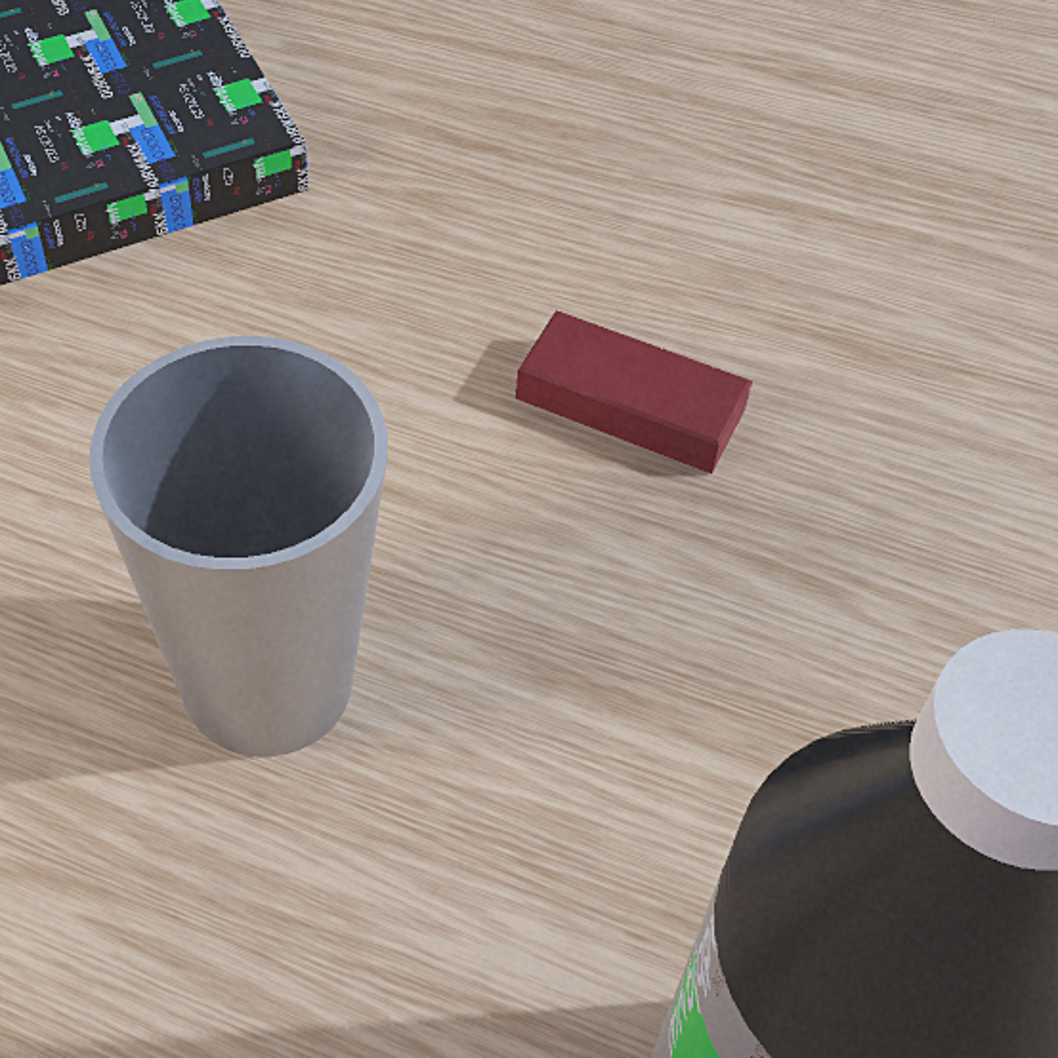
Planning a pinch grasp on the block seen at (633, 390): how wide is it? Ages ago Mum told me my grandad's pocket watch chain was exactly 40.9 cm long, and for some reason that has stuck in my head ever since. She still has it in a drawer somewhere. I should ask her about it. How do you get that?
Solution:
Distance ≈ 48.9 cm
Opposite edges: (613, 436), (648, 345)
Size in pixels = √((648 - 613)² + (436 - 345)²) = 97 px
Focal length ≈ 1630 px
True size = distance × size in pixels / focal length = 48.9 × 97 / 1630 = 2.9 cm
